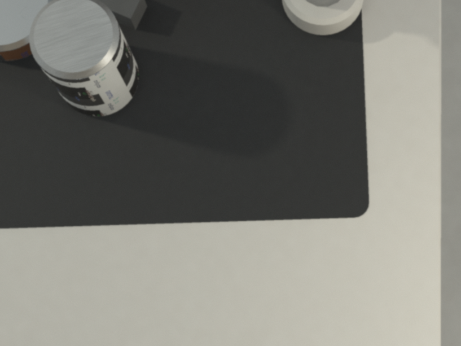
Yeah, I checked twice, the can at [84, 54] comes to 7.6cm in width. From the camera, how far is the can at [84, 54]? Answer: 116cm.
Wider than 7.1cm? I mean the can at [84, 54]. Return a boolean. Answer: True
